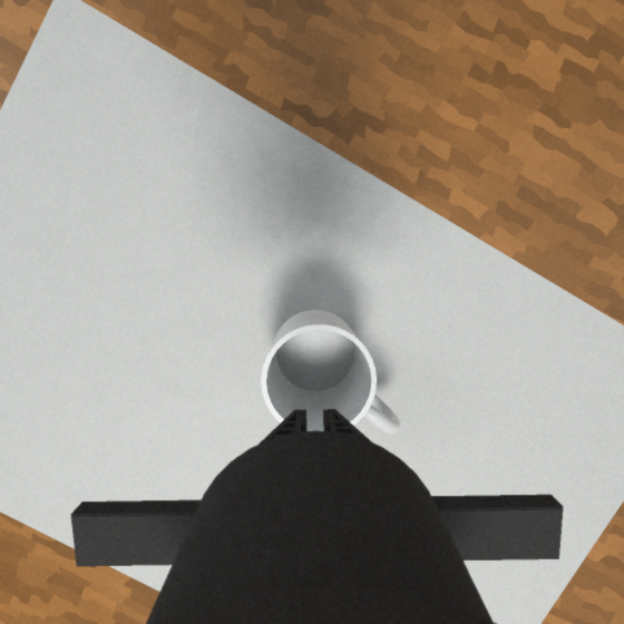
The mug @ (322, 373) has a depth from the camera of 330 mm.
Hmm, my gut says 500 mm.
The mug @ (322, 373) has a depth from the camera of 330 mm.
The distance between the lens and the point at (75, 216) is 318 mm.
